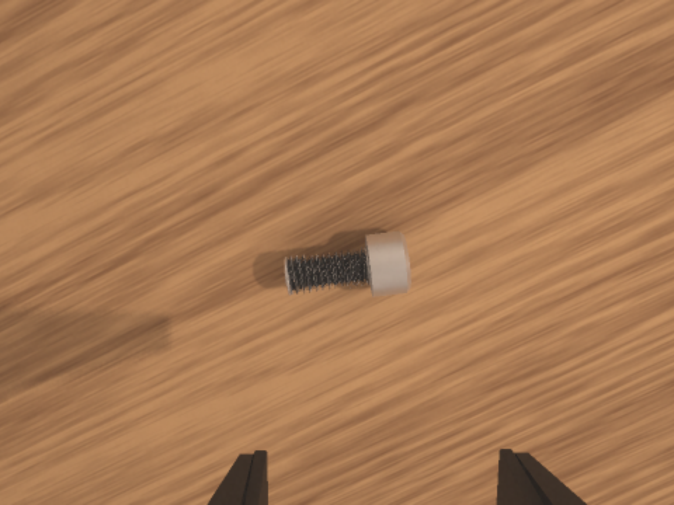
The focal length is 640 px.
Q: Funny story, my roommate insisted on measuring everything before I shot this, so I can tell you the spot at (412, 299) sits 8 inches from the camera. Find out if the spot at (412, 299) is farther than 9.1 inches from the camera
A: No
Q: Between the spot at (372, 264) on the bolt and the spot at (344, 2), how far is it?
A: 3 inches
